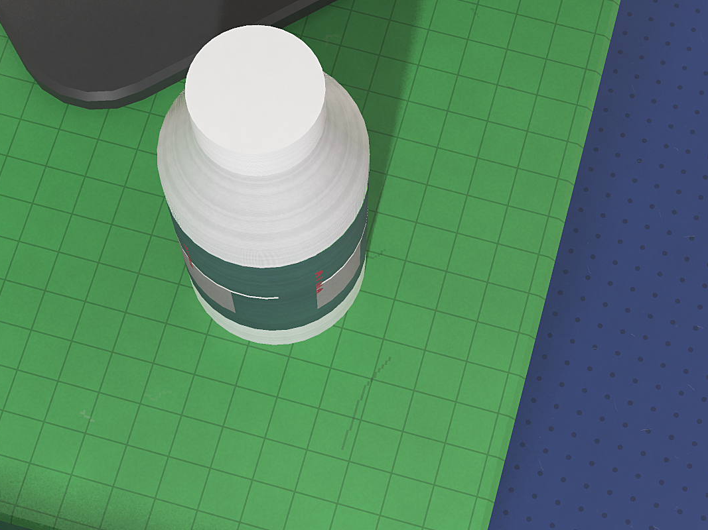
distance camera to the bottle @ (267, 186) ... 35.5 cm
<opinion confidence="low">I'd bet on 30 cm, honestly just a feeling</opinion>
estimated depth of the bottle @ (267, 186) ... 35.5 cm
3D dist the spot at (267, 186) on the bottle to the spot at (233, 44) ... 3.2 cm
